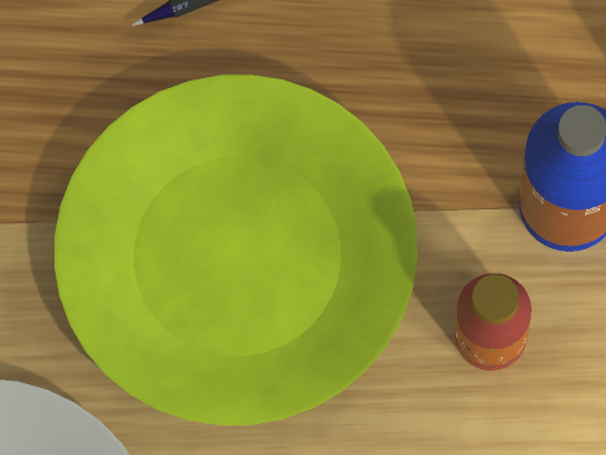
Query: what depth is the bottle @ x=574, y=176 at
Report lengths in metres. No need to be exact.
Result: Around 2 meters
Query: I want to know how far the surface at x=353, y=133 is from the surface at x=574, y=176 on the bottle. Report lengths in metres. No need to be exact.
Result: Around 0.2 meters
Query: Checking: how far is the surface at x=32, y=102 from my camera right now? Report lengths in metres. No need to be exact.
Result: Around 2.2 meters
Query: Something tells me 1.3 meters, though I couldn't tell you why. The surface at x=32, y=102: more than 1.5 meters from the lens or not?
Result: Yes
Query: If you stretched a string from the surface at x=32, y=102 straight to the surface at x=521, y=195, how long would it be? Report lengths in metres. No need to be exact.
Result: Around 0.3 meters
